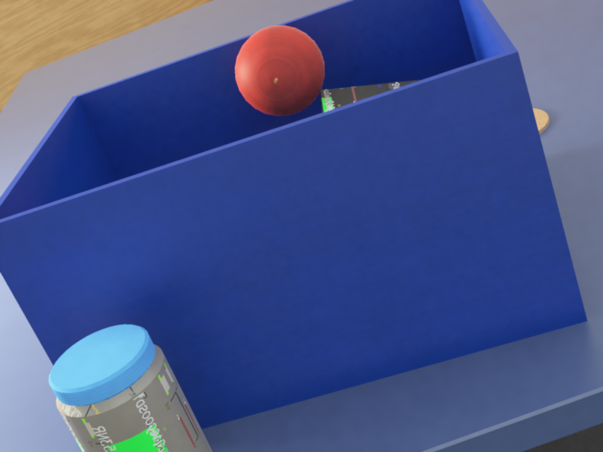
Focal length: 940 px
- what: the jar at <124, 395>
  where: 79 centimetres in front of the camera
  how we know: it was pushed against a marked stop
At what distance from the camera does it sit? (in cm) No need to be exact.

79

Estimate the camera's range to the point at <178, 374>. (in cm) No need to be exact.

94

